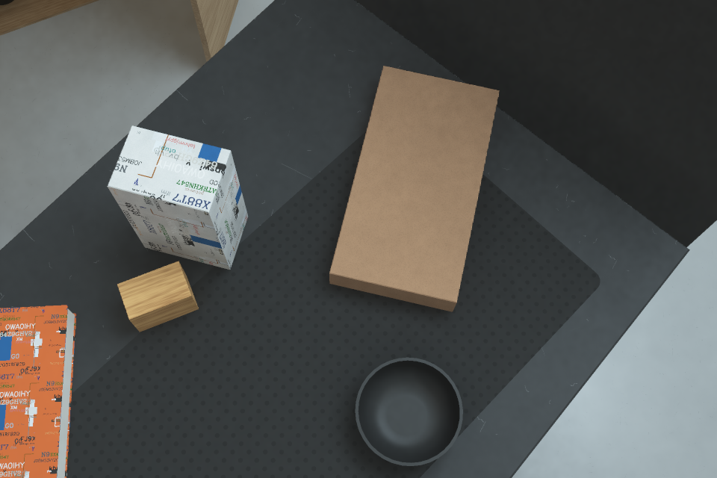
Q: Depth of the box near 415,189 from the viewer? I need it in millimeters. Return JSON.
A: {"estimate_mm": 904}
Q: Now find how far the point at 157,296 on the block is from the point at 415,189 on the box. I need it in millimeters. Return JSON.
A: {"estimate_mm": 285}
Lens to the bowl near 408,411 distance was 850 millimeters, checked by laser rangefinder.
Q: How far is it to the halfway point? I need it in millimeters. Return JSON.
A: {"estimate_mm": 425}
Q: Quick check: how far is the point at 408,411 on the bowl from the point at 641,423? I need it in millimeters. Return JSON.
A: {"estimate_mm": 1093}
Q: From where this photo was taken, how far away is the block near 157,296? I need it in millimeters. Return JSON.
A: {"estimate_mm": 840}
